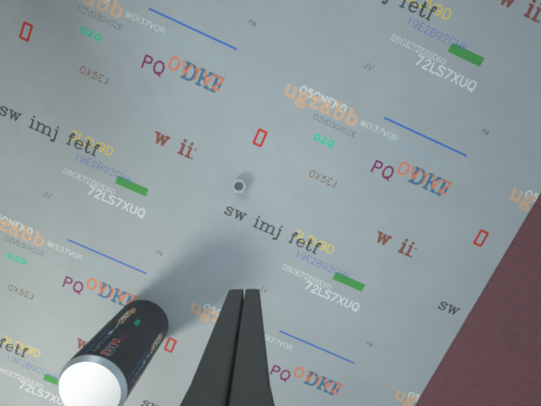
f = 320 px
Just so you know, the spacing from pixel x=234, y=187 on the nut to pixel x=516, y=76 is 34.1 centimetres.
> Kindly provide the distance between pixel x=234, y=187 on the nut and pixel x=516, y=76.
34.1 centimetres
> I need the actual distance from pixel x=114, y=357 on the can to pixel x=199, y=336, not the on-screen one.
About 13.1 centimetres
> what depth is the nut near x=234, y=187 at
About 37.7 centimetres
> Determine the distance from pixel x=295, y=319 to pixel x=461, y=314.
About 20.8 centimetres
